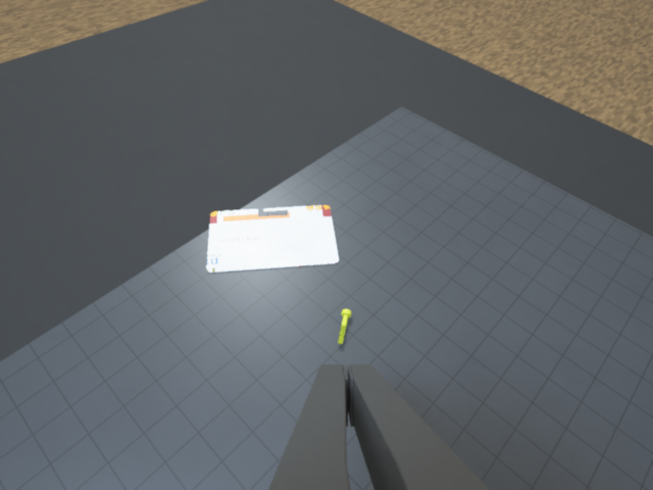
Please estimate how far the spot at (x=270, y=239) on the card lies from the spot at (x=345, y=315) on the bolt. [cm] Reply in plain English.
Going straight from the spot at (x=270, y=239) on the card to the spot at (x=345, y=315) on the bolt covers 7.9 centimetres.

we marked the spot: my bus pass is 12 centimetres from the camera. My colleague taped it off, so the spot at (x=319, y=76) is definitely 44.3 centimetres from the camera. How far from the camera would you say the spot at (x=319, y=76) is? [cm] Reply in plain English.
The camera is separated from the spot at (x=319, y=76) by 44.3 centimetres.

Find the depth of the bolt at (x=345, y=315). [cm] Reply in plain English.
Measured from the camera, the bolt at (x=345, y=315) is 25.6 centimetres away.

